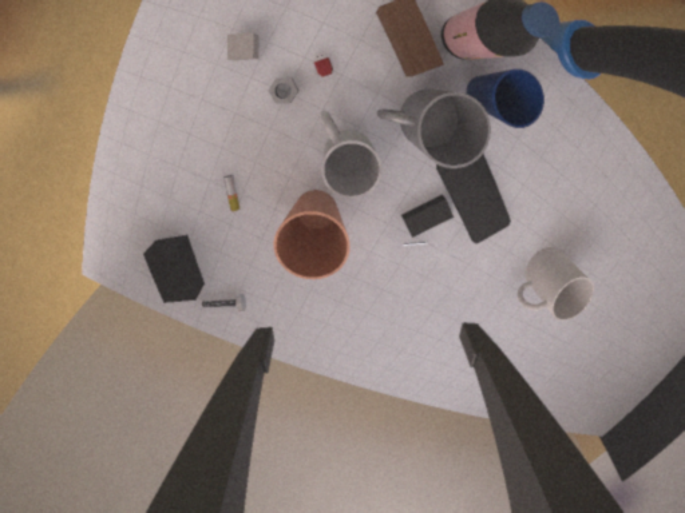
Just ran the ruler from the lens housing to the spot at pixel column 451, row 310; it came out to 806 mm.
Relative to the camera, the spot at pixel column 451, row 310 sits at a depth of 806 mm.
